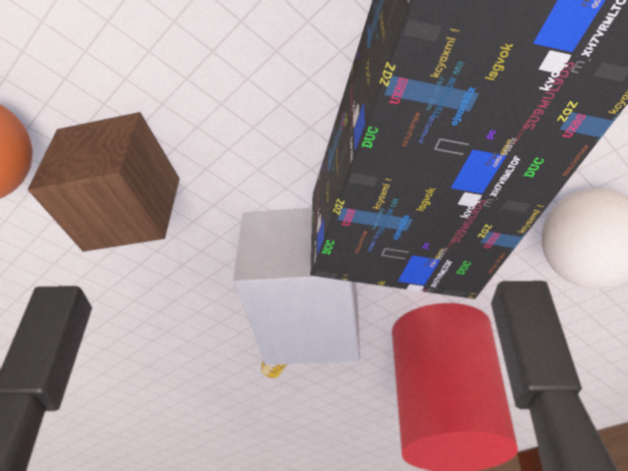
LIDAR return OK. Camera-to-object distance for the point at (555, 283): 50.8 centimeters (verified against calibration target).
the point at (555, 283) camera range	50.8 centimeters.
